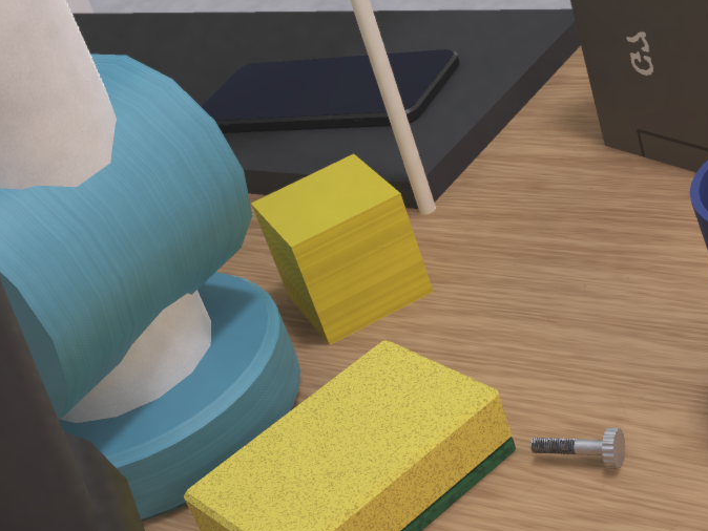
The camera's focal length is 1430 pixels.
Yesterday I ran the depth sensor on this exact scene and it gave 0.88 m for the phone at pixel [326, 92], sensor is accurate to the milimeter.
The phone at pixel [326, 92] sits 0.88 m from the camera.
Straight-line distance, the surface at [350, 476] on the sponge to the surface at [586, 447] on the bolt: 0.09 m.
